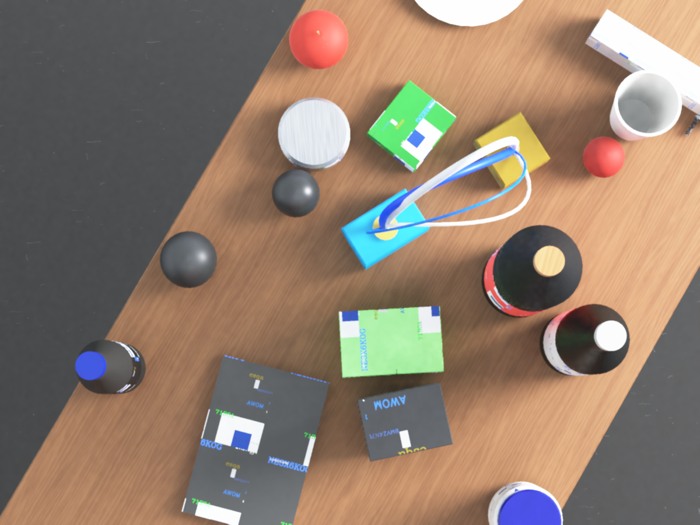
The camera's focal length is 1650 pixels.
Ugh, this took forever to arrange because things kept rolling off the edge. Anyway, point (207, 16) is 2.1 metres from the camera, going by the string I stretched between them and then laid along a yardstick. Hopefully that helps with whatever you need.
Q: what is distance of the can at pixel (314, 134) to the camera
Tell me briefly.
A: 1.49 metres from the camera.
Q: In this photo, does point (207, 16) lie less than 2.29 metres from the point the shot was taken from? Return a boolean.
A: true
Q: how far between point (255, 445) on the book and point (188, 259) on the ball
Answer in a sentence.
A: I get 0.18 metres.
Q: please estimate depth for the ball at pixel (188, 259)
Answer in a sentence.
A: The depth is 1.46 metres.
